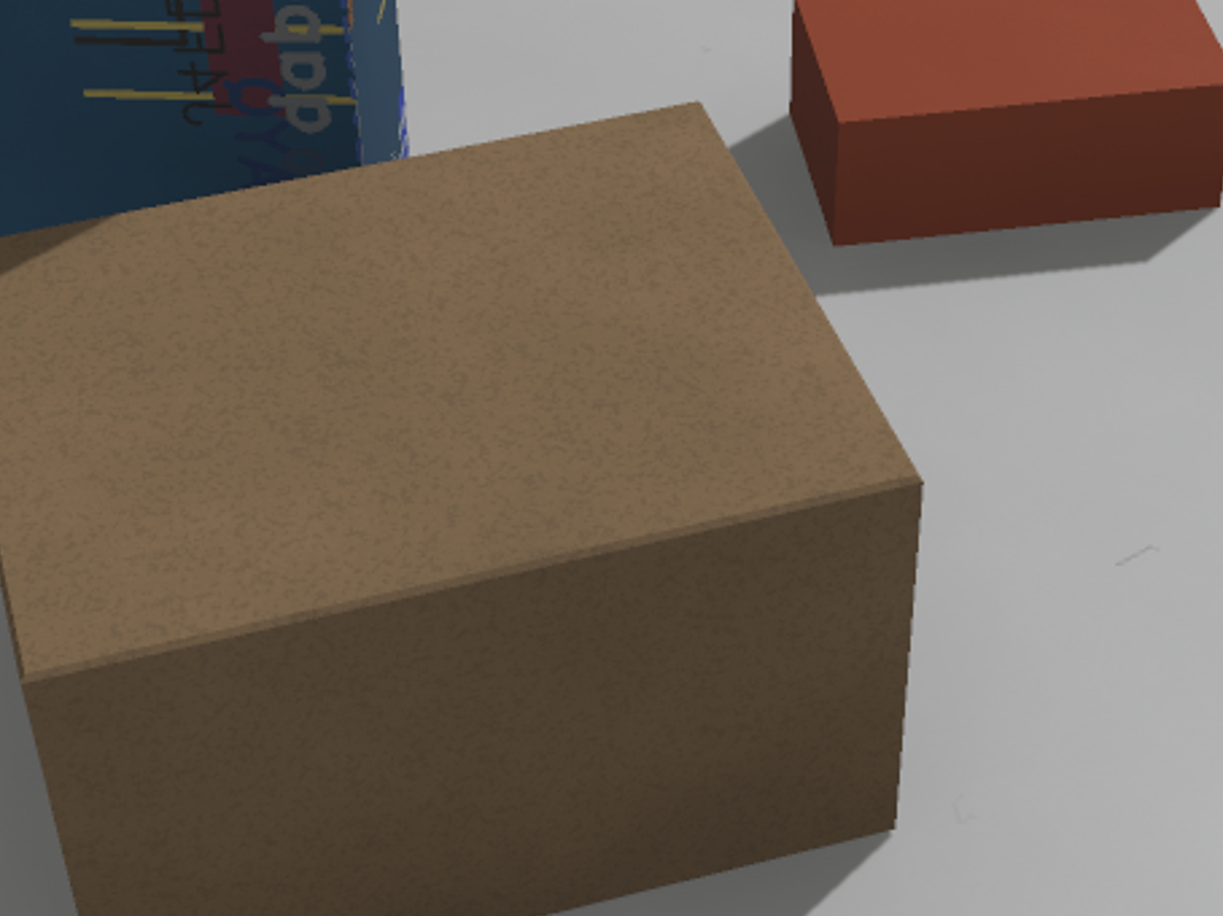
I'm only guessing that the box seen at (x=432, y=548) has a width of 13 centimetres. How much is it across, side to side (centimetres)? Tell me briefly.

Approximately 11.6 cm.

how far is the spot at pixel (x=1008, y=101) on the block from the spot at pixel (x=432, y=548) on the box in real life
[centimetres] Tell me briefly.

18.9 cm

